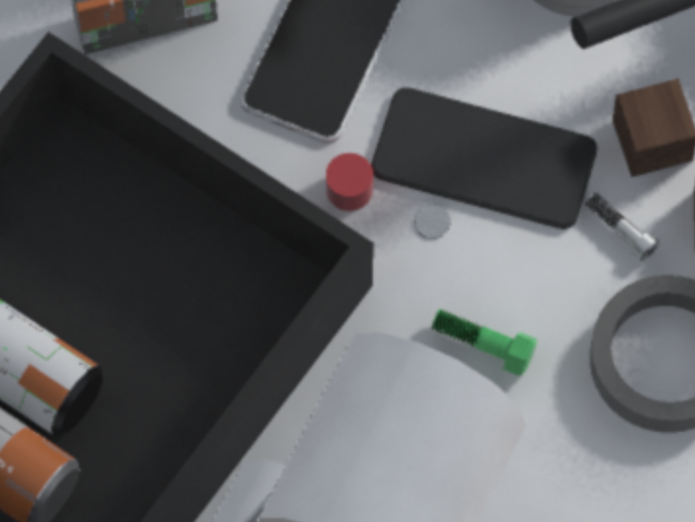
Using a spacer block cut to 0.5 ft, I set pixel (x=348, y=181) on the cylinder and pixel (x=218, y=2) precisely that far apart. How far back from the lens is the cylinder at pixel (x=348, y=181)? 7.4 ft.
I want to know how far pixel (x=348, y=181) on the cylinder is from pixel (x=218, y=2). Straight line: 0.5 ft.
